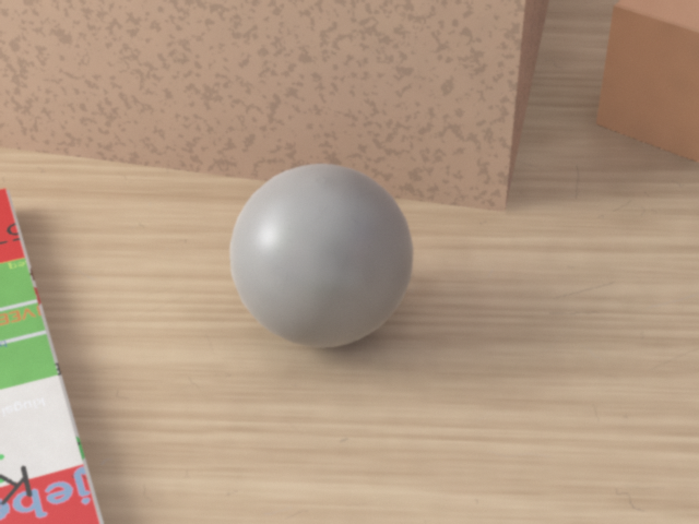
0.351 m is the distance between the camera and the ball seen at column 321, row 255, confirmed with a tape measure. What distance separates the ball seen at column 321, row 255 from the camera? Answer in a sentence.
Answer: The ball seen at column 321, row 255 sits 0.351 m from the camera.
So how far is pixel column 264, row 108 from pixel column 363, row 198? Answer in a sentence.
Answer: The straight-line distance between pixel column 264, row 108 and pixel column 363, row 198 is 0.094 m.
